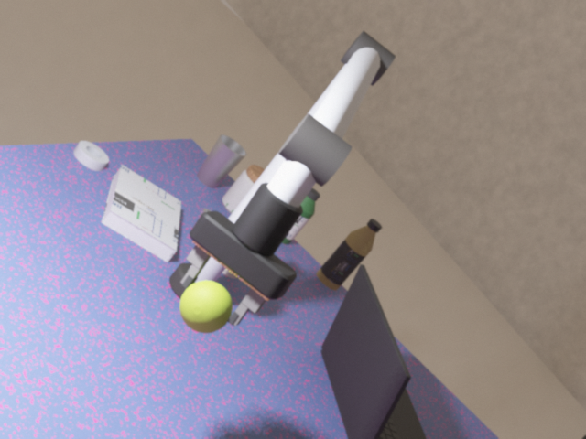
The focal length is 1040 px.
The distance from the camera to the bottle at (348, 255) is 7ft.
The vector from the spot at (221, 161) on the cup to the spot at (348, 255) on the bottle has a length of 1.1ft.
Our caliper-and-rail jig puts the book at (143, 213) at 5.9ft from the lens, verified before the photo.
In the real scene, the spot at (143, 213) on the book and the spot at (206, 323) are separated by 1.8ft, point to point.
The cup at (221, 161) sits 7ft from the camera.
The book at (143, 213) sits 5.9ft from the camera.
